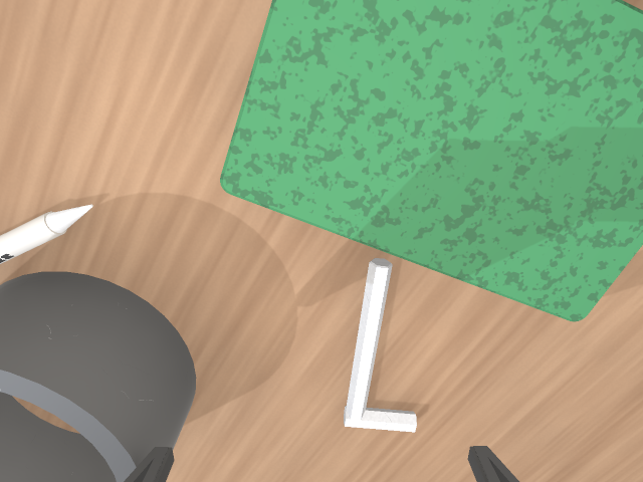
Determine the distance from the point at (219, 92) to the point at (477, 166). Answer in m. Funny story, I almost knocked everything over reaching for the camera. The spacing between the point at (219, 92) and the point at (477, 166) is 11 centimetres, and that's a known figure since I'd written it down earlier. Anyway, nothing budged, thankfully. 0.11 m.
